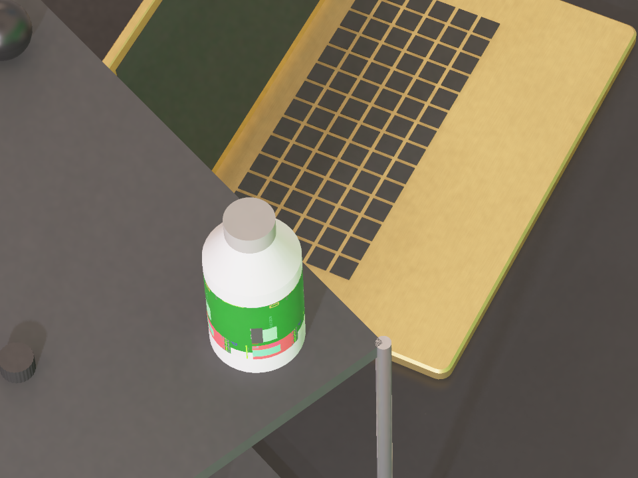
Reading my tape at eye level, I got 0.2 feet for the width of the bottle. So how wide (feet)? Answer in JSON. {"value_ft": 0.2}
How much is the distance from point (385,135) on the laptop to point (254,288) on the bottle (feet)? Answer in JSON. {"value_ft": 2}
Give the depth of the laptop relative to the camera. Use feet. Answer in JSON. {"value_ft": 8.1}
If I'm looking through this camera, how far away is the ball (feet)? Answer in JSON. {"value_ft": 6.8}
